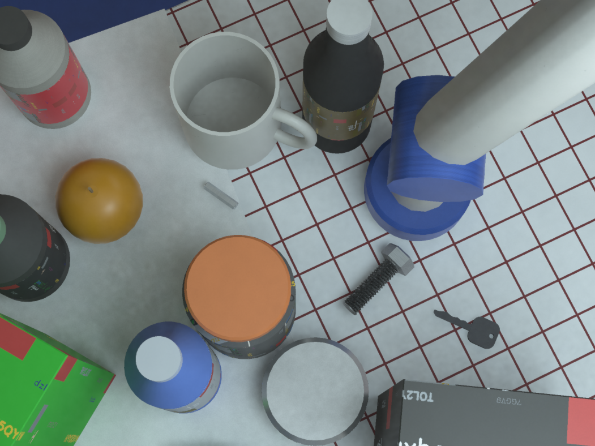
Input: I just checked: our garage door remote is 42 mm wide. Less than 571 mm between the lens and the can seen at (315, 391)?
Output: No
